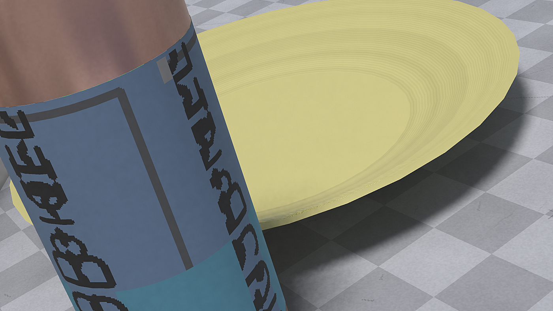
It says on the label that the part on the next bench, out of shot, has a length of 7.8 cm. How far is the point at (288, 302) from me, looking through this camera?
23.4 cm from the camera.

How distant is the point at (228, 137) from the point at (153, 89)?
It comes to 2.9 cm.

